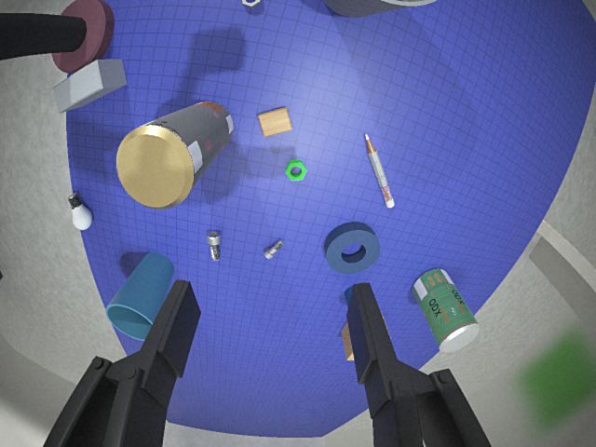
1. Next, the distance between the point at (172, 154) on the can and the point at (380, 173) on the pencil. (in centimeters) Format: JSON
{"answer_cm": 21.5}
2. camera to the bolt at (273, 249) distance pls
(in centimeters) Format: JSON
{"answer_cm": 31.6}
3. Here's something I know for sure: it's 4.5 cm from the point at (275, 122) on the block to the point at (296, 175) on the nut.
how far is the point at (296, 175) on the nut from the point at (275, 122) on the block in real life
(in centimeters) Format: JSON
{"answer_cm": 4.5}
